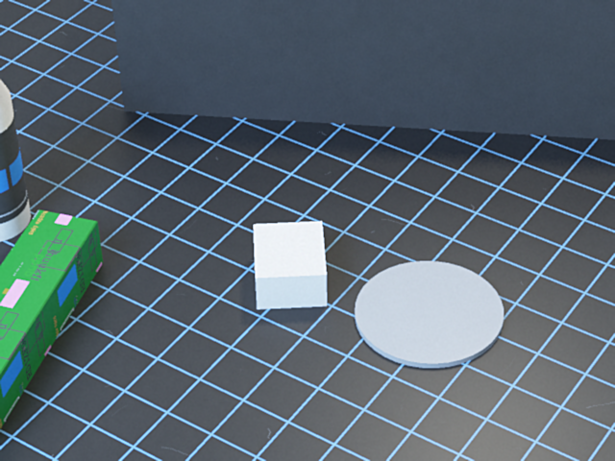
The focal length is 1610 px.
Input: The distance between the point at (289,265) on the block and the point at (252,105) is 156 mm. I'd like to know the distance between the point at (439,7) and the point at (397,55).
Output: about 40 mm
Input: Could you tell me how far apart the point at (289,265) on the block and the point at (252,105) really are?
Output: 156 mm
